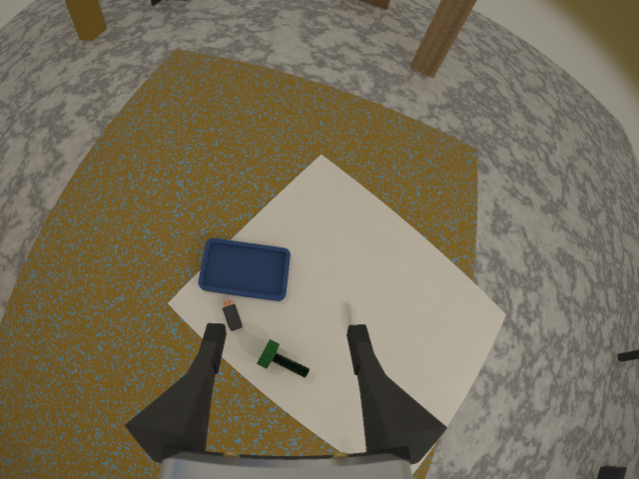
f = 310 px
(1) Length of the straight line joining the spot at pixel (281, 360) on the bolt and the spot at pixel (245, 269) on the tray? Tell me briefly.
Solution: Roughly 140 mm.
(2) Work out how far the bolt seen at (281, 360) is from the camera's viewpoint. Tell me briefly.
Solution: 376 mm or so.
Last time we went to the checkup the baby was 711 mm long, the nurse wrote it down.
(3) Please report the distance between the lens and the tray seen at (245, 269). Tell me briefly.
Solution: It's roughly 433 mm from the lens.
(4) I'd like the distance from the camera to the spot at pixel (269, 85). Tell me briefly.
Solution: 585 mm or so.
